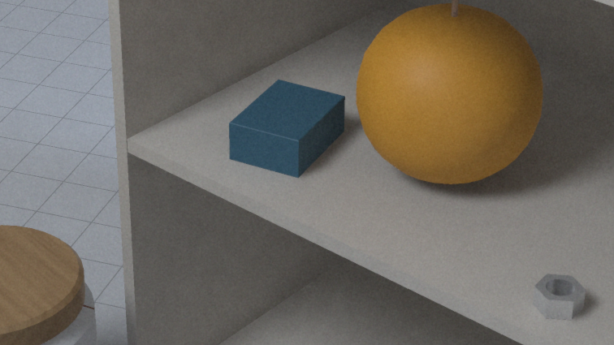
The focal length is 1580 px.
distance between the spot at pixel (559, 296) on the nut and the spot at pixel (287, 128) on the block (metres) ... 0.142
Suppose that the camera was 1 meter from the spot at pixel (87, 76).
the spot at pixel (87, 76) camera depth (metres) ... 1
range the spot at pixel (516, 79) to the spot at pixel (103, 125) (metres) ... 0.409
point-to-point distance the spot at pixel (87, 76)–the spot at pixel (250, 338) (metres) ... 0.298
